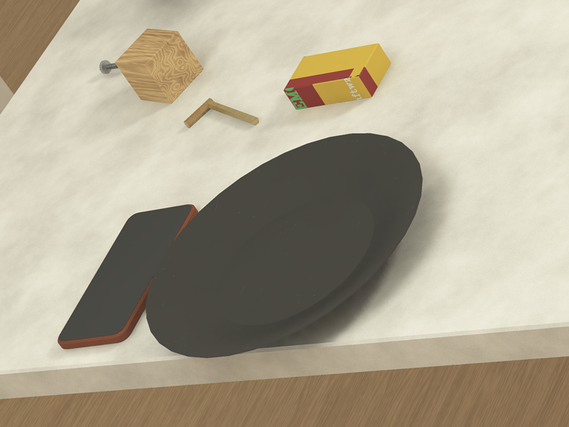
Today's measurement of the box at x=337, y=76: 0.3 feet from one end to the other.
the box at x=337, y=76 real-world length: 0.3 feet
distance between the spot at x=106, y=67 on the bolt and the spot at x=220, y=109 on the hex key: 0.7 feet
